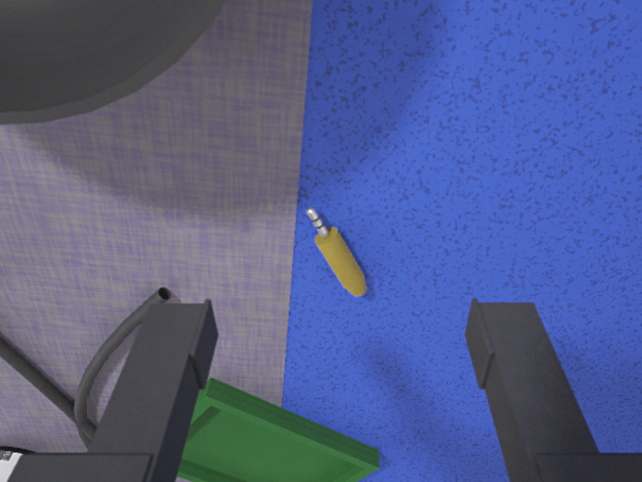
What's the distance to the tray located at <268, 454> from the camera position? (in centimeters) The camera is separated from the tray located at <268, 454> by 29.7 cm.
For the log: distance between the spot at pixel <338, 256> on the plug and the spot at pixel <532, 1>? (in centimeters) Between the spot at pixel <338, 256> on the plug and the spot at pixel <532, 1>, the distance is 10.6 cm.
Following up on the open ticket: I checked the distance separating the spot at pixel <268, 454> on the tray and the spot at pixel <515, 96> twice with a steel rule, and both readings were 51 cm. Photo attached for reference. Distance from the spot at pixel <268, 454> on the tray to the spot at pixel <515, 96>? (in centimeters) The 3D distance between the spot at pixel <268, 454> on the tray and the spot at pixel <515, 96> comes to 51 cm.
